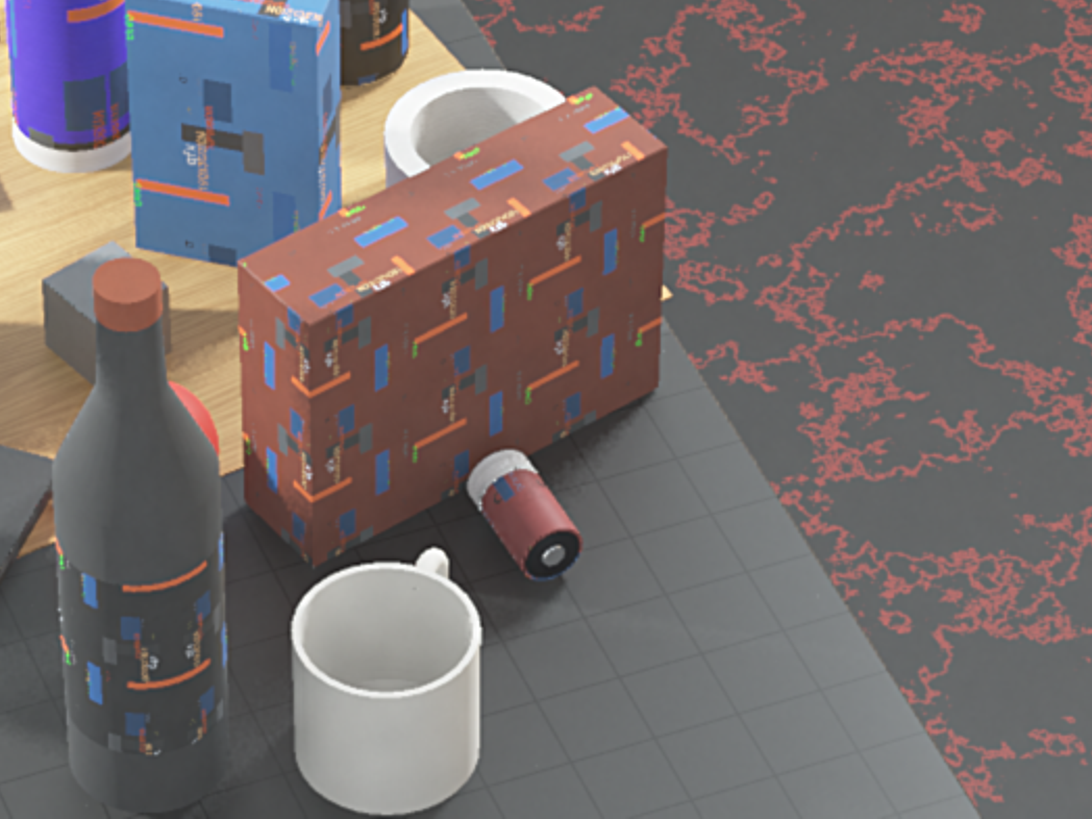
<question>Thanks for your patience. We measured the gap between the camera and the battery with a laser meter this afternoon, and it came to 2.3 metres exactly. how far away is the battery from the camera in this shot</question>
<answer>2.3 metres.</answer>
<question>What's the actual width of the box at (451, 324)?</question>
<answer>Roughly 0.19 metres.</answer>
